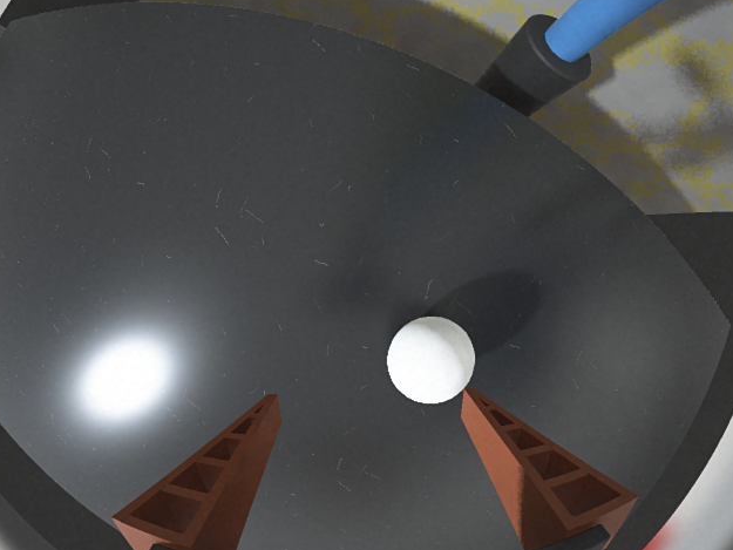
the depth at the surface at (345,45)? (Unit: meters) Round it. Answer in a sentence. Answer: The depth is 0.23 metres.
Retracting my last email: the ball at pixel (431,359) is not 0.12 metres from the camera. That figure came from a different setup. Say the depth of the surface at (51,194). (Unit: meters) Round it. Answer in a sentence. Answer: That's 0.22 metres.
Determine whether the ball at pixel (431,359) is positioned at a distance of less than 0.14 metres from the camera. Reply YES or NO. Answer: NO
